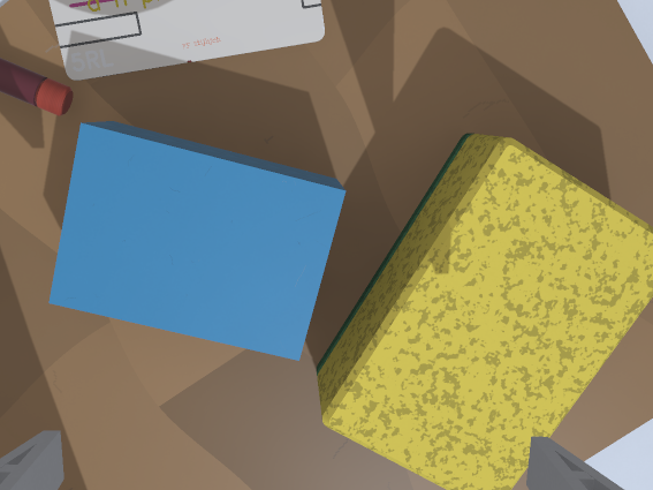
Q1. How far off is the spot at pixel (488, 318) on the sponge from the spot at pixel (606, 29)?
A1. 106 millimetres.

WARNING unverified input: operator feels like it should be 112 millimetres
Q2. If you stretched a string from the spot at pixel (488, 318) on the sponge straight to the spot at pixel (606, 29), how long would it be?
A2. 106 millimetres.

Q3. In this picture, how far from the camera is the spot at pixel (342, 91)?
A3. 202 millimetres.

